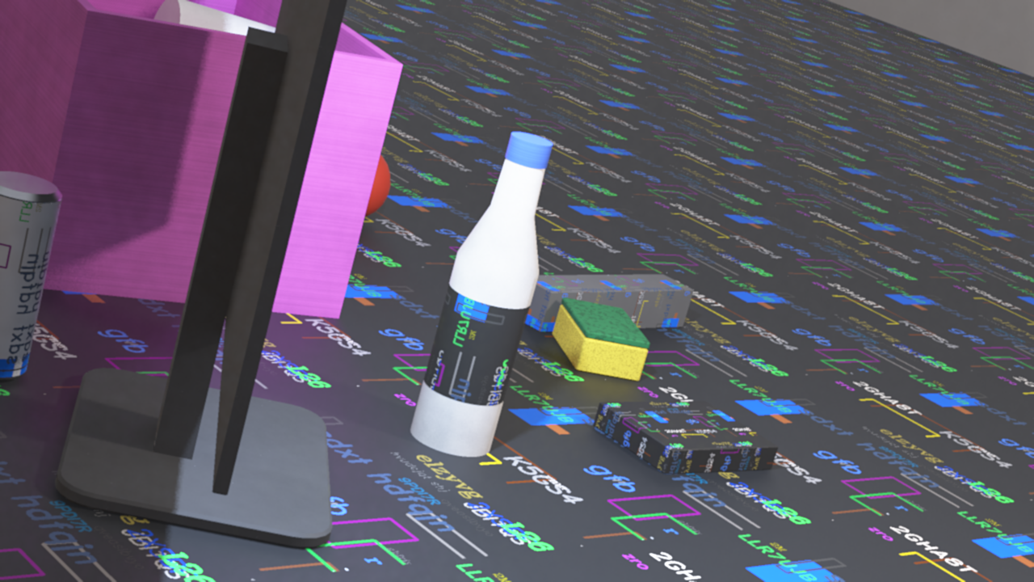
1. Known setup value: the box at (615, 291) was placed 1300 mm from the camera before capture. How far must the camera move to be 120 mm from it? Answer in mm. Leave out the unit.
1180
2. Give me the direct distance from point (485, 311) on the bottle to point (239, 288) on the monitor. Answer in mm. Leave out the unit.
185
